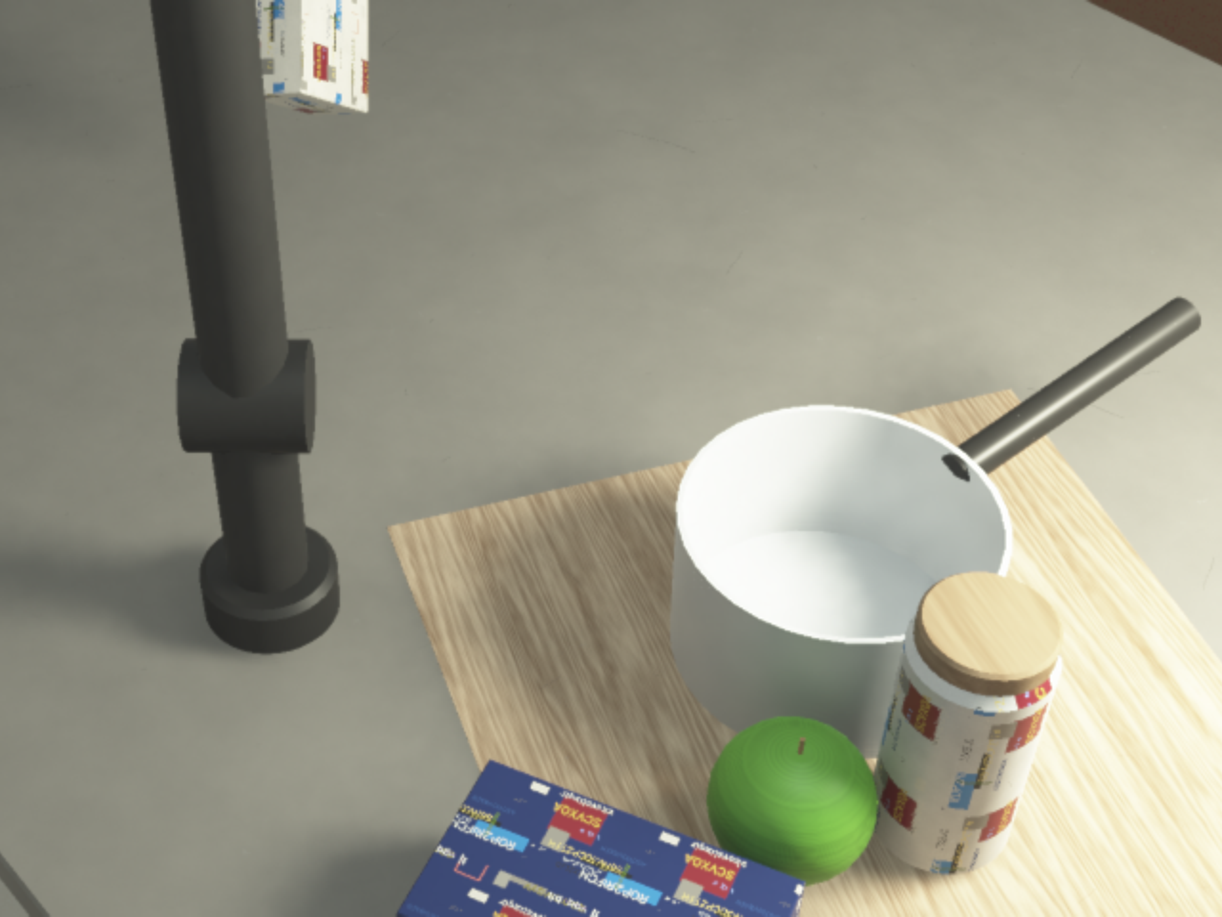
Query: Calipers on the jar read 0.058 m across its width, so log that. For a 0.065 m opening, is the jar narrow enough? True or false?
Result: True
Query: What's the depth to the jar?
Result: Approximately 0.718 m
